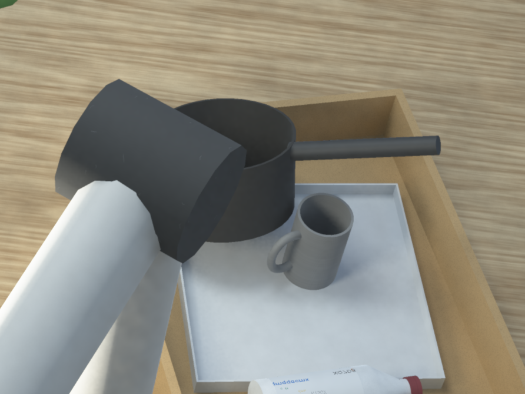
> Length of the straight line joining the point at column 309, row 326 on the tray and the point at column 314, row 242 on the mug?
10cm
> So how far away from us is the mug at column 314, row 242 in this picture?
222cm
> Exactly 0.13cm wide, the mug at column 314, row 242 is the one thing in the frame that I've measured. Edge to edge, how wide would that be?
I think there's been a mix-up: it looks like 7cm, not 0.13cm.
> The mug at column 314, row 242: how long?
11cm
